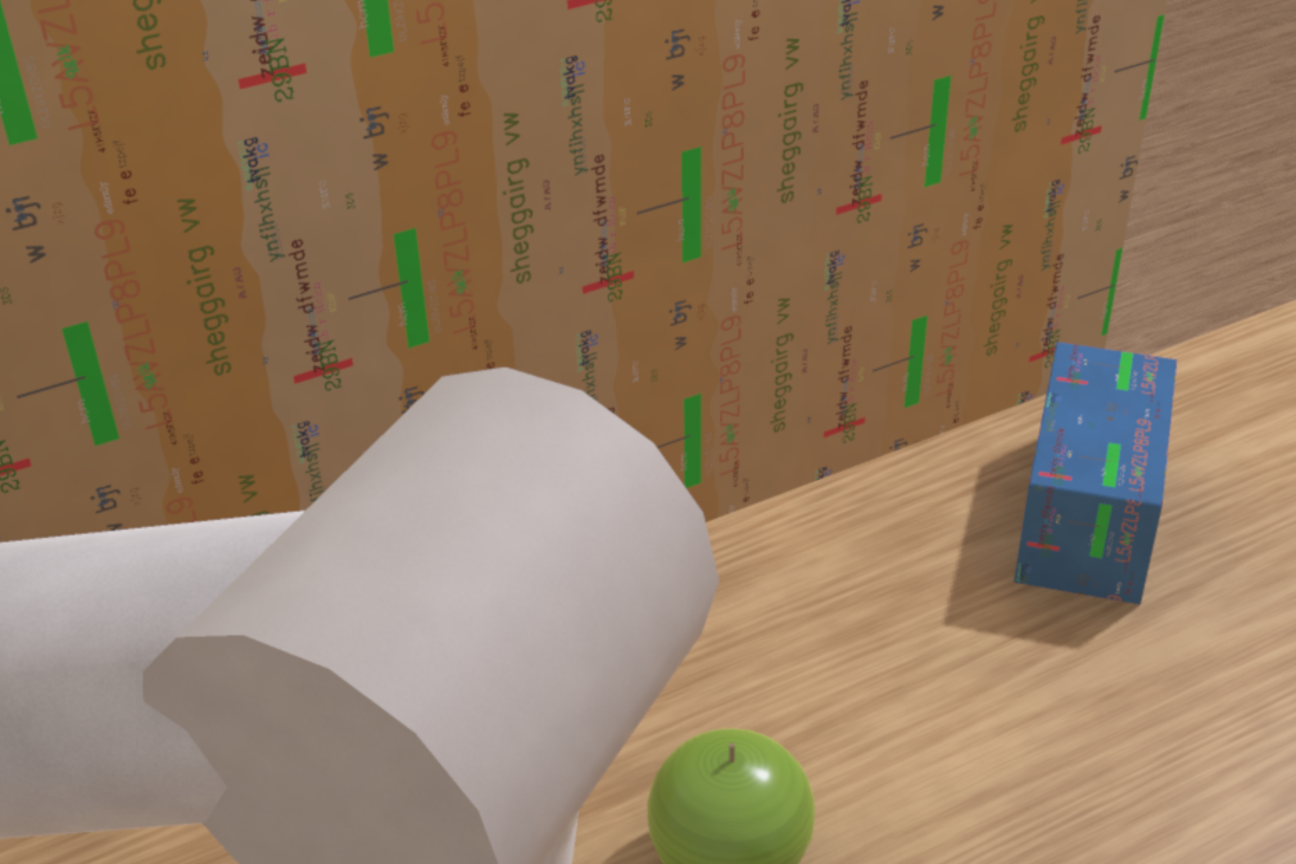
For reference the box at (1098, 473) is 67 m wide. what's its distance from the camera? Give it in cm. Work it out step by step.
67 m can't be right, so I'll go by the picture.
Physical size ≈ 6.7 cm
Opposite edges: (1034, 461), (1162, 482)
Size in pixels = √((1162 - 1034)² + (482 - 461)²) = 130 px
Focal length ≈ 1750 px
Depth = focal length · physical size / size in pixels = 1750 · 6.7 / 130 = 90.2 cm
